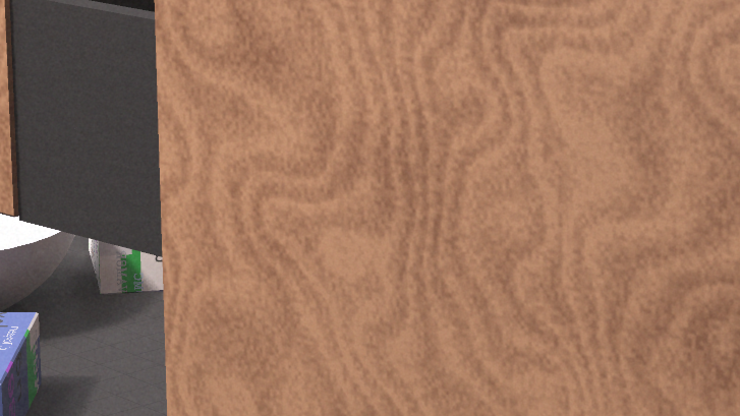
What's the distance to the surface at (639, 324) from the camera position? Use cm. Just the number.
74
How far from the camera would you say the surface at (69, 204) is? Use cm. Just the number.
91
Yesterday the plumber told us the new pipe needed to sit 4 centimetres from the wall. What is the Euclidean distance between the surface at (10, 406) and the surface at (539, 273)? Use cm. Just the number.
36
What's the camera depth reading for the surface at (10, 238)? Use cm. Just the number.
127
